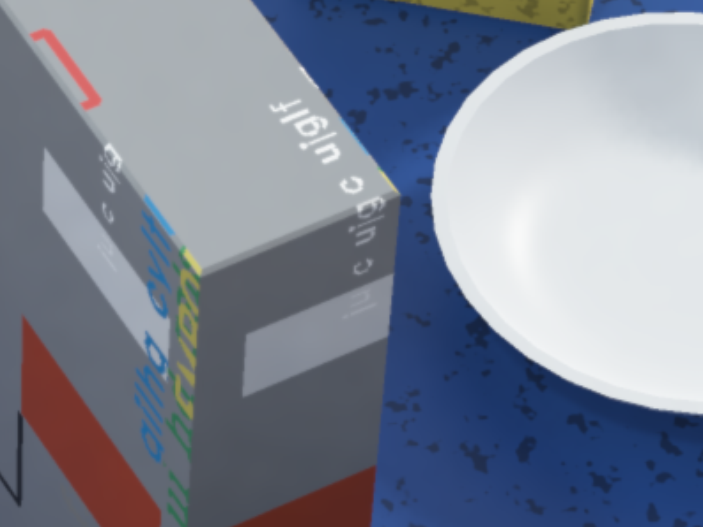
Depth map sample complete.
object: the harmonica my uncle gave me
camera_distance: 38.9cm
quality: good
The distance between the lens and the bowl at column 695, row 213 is 115.9cm.
